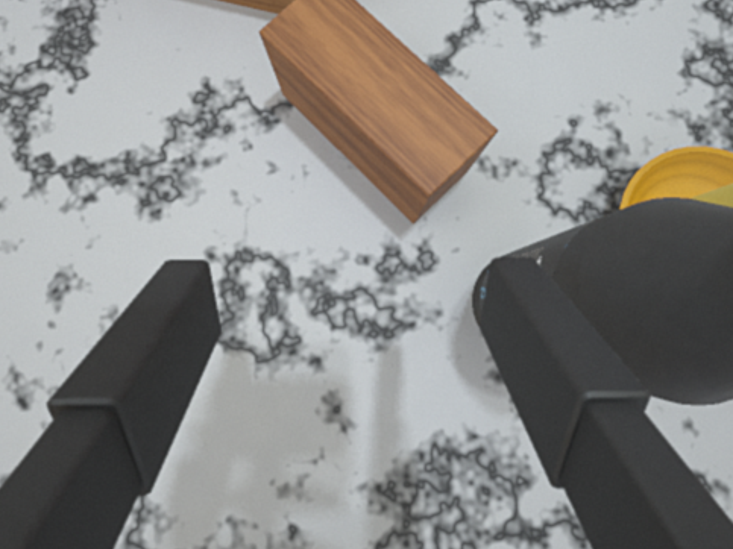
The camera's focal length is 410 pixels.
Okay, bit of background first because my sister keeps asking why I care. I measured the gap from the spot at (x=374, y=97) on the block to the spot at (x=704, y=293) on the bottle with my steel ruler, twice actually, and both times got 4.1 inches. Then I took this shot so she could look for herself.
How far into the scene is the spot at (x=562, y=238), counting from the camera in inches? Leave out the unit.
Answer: 4.1
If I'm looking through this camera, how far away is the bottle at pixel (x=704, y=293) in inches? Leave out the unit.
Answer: 2.6
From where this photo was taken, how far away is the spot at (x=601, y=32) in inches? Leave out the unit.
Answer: 7.1
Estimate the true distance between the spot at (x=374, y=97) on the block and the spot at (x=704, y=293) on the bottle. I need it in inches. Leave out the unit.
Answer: 4.1
